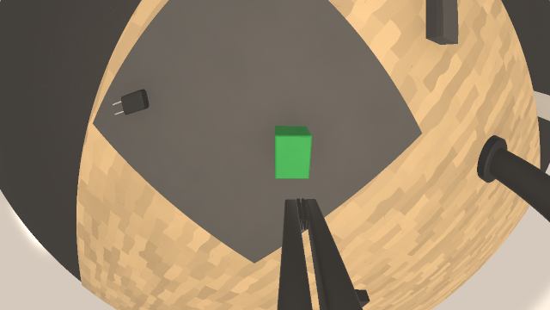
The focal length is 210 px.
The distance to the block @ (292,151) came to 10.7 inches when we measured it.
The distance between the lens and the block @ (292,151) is 10.7 inches.
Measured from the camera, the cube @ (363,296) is 18.5 inches away.
